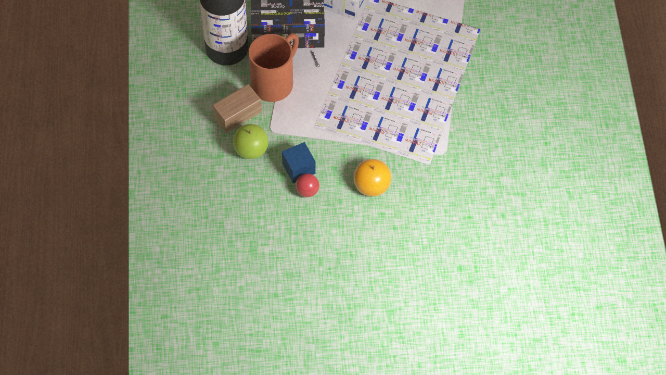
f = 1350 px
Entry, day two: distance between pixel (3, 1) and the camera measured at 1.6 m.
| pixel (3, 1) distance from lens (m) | 1.6 |
